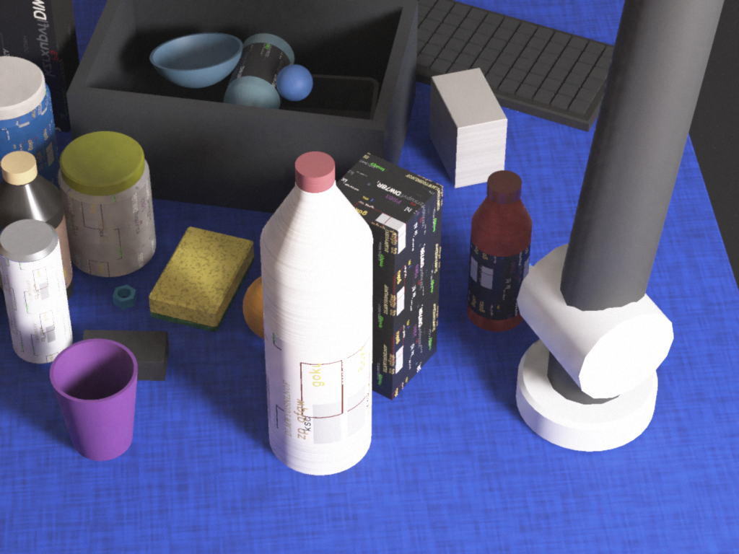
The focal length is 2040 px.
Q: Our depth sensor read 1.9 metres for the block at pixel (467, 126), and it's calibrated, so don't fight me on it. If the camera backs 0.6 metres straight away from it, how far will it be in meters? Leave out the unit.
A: 2.5
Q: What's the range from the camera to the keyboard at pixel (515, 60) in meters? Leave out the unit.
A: 2.07
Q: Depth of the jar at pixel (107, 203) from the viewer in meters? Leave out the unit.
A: 1.79
